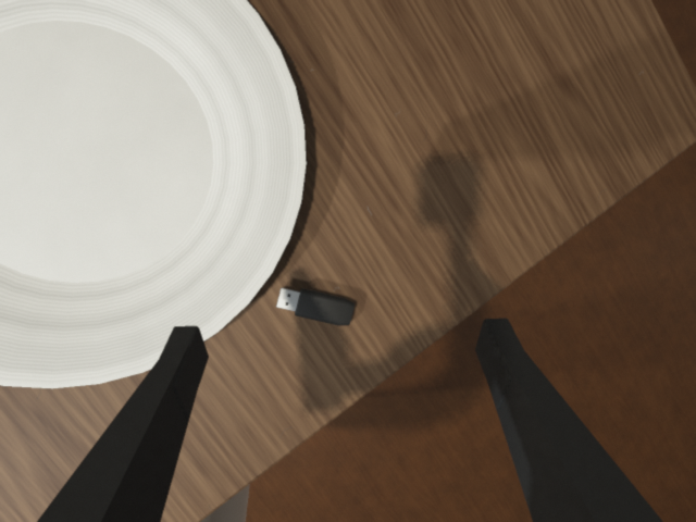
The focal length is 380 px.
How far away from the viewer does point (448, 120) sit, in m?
about 0.257 m
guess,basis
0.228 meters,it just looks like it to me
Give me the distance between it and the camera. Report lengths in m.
about 0.257 m
